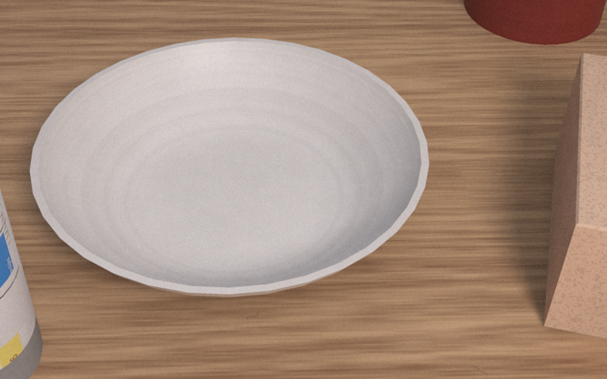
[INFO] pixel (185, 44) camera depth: 16 in
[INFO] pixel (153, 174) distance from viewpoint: 15 in
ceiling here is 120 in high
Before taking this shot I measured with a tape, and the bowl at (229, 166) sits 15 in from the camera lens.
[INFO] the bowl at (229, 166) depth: 15 in
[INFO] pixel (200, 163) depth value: 15 in
